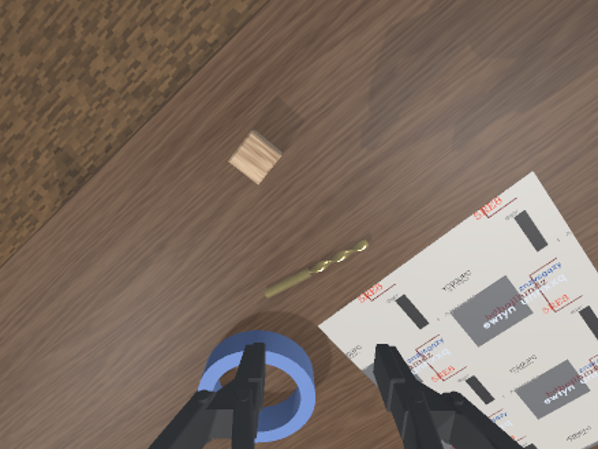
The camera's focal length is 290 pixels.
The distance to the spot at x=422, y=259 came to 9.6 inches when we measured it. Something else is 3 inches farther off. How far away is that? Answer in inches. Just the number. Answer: 12.6
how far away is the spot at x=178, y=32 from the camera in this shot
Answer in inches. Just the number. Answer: 34.6
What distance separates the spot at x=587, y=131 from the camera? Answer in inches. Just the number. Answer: 8.5
